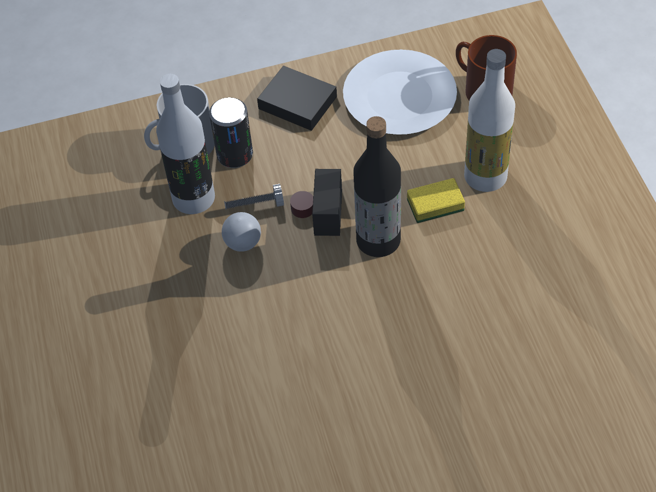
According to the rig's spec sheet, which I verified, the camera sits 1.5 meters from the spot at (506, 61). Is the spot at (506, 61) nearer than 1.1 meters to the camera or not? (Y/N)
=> N
